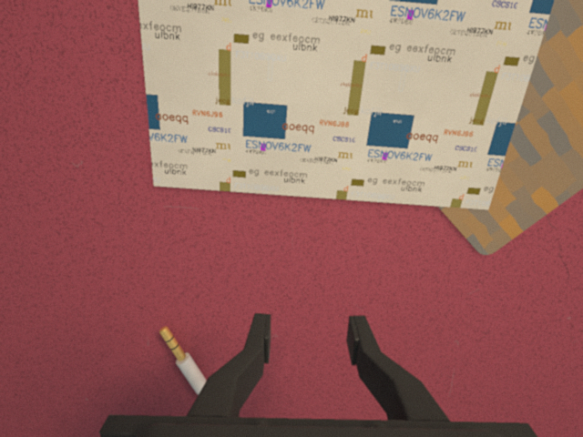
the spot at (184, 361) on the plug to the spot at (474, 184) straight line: 0.233 meters
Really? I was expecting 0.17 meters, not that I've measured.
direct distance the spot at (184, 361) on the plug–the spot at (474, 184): 0.233 meters
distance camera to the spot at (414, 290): 0.222 meters
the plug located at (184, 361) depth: 0.233 meters
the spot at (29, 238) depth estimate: 0.208 meters
